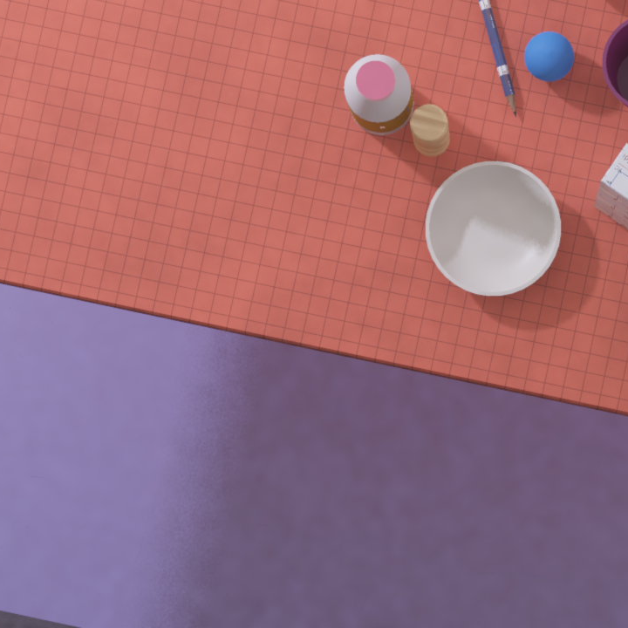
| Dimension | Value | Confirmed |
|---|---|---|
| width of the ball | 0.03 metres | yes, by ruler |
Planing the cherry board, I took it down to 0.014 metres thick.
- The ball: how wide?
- 0.03 metres
